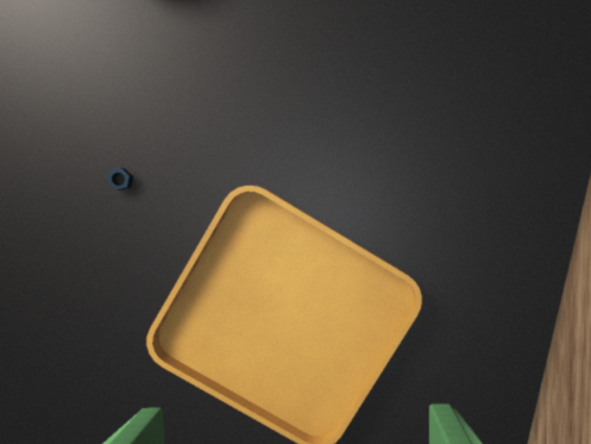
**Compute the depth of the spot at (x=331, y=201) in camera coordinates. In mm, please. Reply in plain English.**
225 mm from the camera.

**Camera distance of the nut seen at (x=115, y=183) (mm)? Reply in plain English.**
The depth is 230 mm.

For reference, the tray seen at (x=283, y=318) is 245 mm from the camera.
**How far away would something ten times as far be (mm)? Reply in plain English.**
That would be 2450 mm.

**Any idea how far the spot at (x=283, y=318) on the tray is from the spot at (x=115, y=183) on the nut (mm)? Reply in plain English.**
I get 115 mm.

